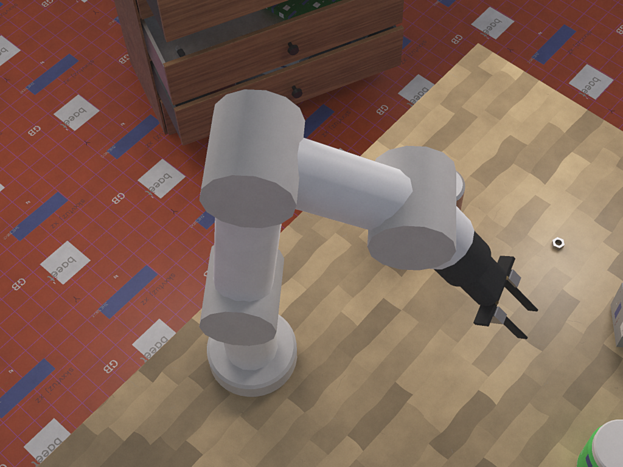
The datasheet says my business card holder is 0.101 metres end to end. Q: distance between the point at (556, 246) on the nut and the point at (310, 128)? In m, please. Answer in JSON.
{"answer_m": 1.31}
